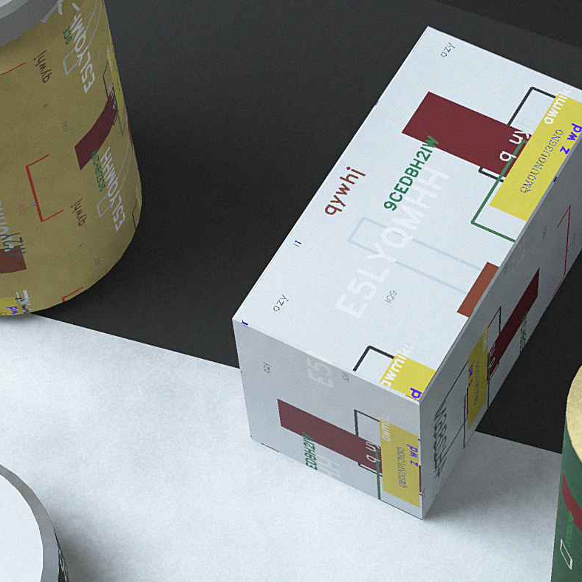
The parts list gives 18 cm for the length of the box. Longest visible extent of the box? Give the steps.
True size = 18.0 cm (from the question)
No estimate is needed, so the answer is 18.0 cm.
